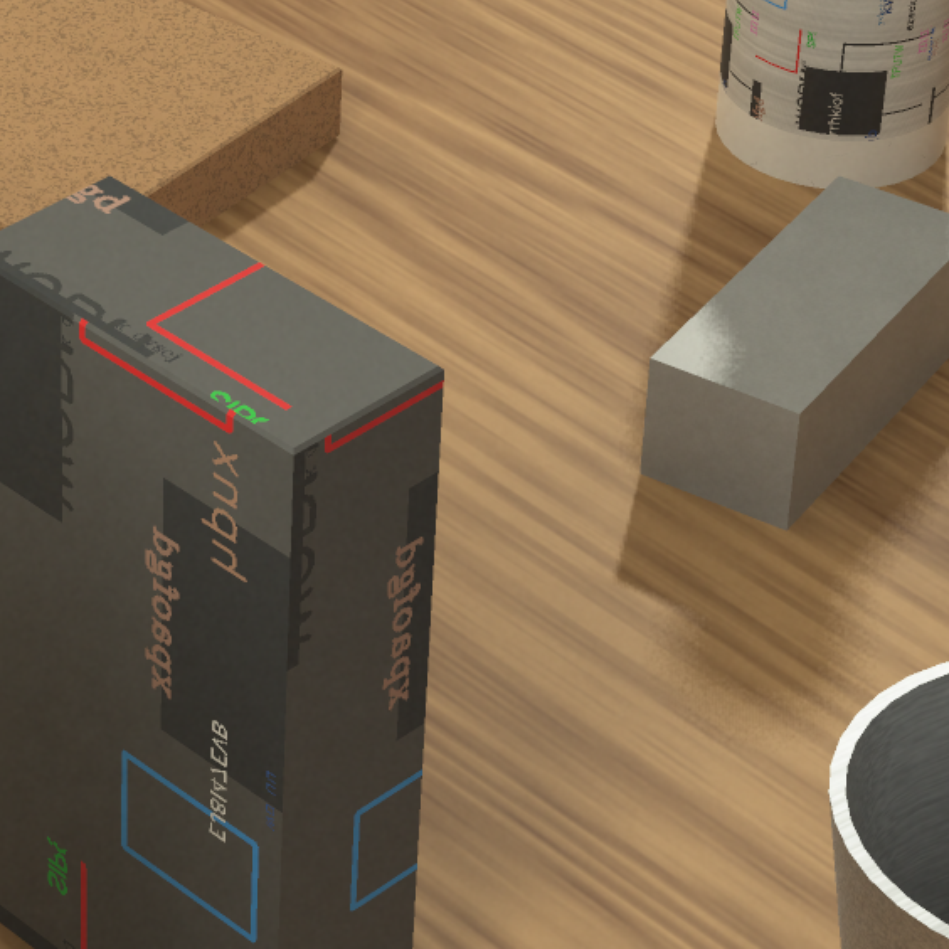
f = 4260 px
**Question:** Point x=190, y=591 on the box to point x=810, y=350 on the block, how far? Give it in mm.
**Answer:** 265

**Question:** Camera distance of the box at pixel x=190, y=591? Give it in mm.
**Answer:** 785

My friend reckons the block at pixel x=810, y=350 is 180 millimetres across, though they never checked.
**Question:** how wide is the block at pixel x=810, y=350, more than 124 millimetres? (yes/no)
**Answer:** No

